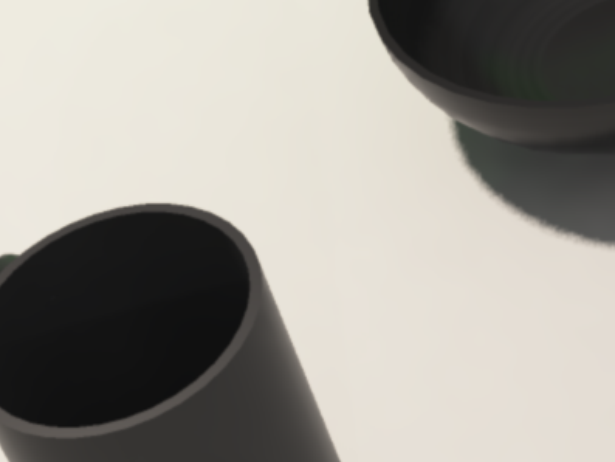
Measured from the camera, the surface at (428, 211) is 69.8 cm away.
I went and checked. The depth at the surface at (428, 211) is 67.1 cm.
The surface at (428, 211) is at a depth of 67.1 cm.
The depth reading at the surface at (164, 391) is 59.7 cm.
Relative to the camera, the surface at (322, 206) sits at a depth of 68.5 cm.
